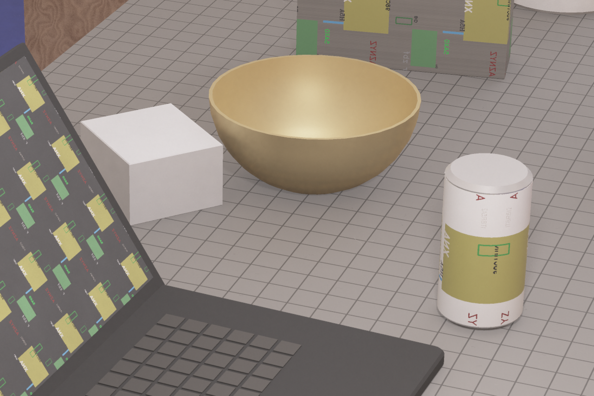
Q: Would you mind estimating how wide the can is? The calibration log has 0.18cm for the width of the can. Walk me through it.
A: 0.18cm can't be right, so I'll go by the picture.
Depth ≈ 164.4 cm
Edge pixels: (441, 239), (527, 244)
Size in the image = √((527 − 441)² + (244 − 239)²) = 86 px
Focal length ≈ 2180 px
Actual size = depth × size in the image / focal length = 164.4 × 86 / 2180 = 6.5 cm
